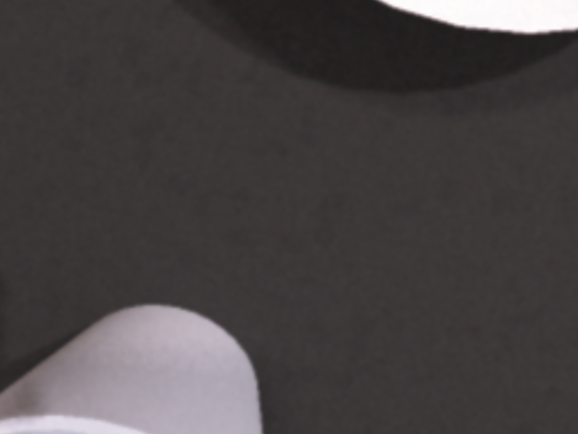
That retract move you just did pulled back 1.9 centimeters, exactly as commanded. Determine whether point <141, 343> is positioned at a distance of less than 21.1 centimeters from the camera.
Yes.
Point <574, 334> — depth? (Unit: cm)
20.8
